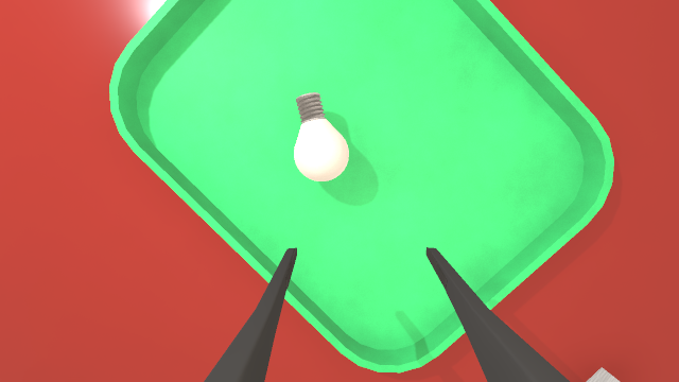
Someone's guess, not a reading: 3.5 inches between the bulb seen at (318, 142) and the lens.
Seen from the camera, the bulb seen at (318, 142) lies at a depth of 6.8 inches.
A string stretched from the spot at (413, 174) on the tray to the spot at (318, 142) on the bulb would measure 3 inches.
